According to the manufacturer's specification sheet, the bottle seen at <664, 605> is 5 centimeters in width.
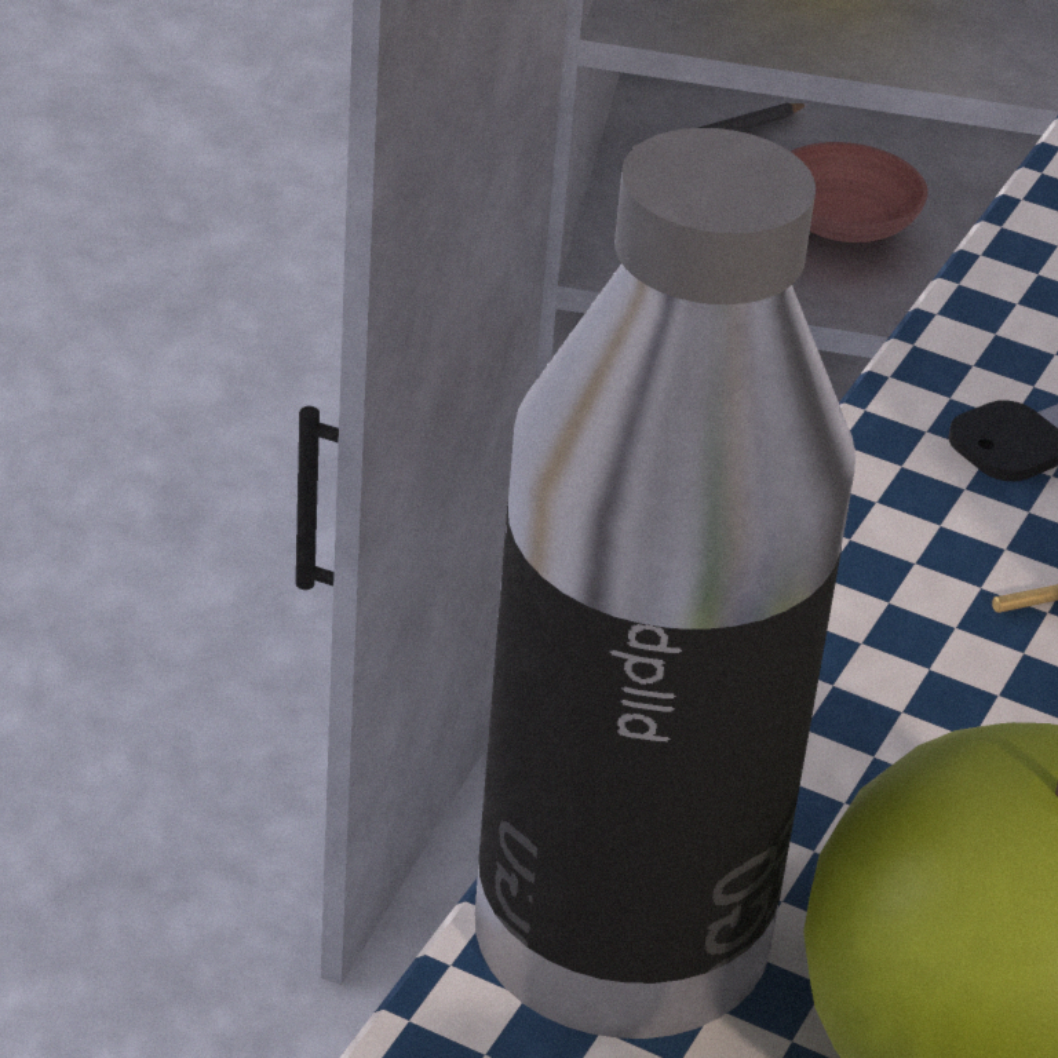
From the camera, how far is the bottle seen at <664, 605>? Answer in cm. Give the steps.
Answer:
Real size = 5.0 cm (your figure)
Edges: (503, 568), (832, 597)
Apparent size = √((832 − 503)² + (597 − 568)²) = 330 px
Focal length ≈ 2890 px
Distance from the camera = focal length × real size ÷ apparent size = 2890 × 5.0 ÷ 330 = 43.8 cm
